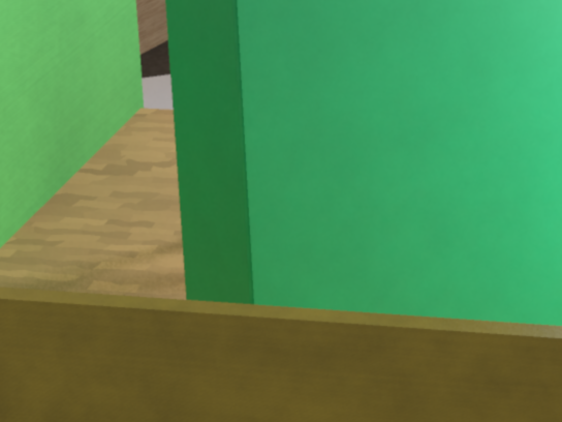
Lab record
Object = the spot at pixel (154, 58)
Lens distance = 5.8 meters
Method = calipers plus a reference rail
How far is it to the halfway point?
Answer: 2.9 meters
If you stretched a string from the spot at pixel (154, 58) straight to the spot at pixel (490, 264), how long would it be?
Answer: About 3.88 meters
